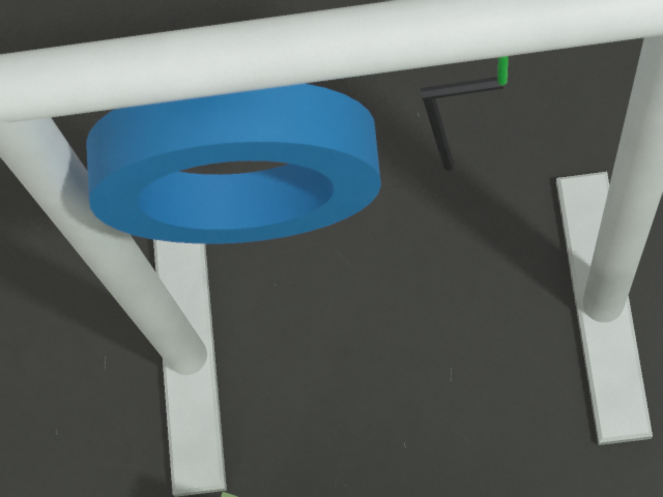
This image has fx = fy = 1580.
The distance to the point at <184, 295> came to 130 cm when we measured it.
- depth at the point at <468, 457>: 125.6 cm
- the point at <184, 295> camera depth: 130 cm
